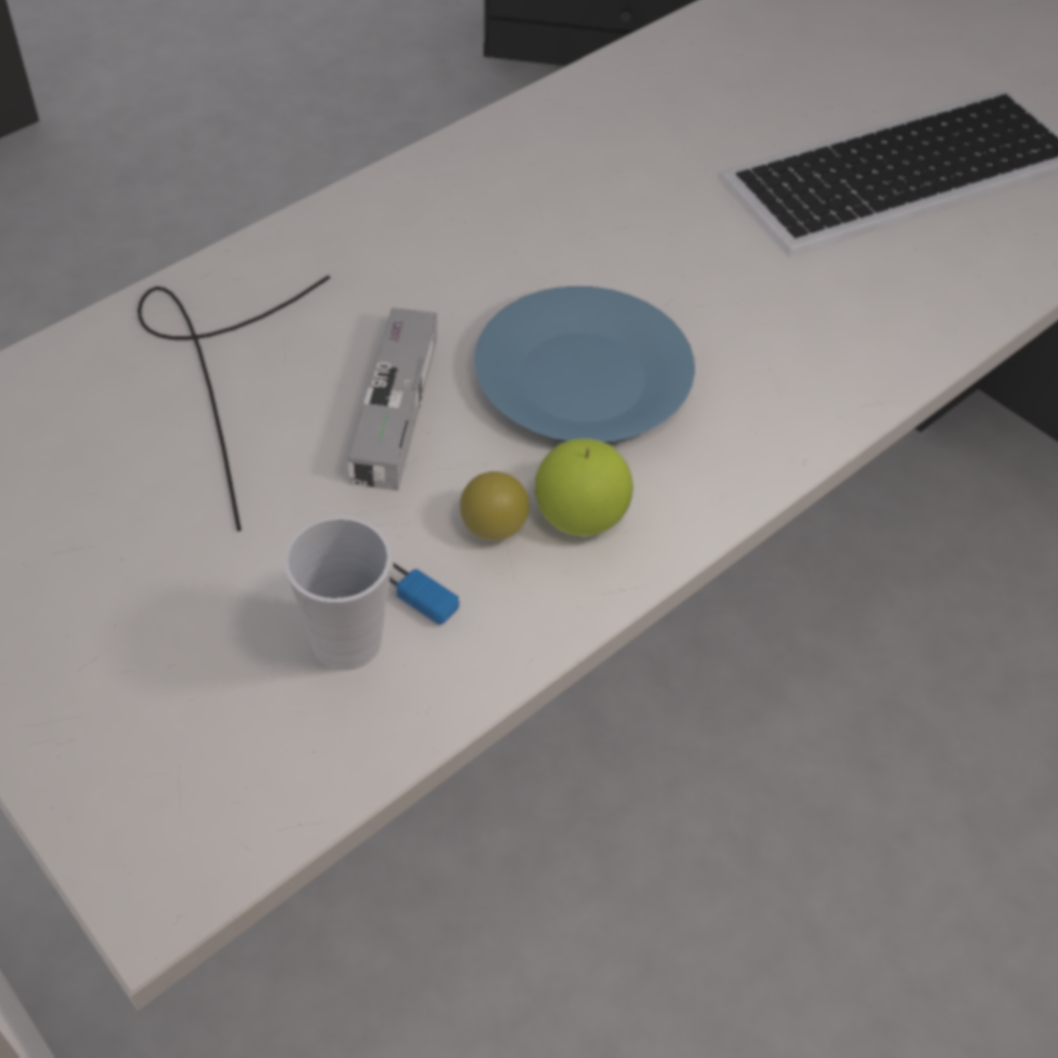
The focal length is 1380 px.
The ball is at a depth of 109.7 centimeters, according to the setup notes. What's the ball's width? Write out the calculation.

Distance from the camera ~ 109.7 cm, as given
Endpoints: (469, 481), (518, 530)
Apparent span = sqrt((518 - 469)**2 + (530 - 481)**2) = 69 px
Real span = distance from the camera * apparent span / focal length = 109.7 * 69 / 1380 = 5.5 cm
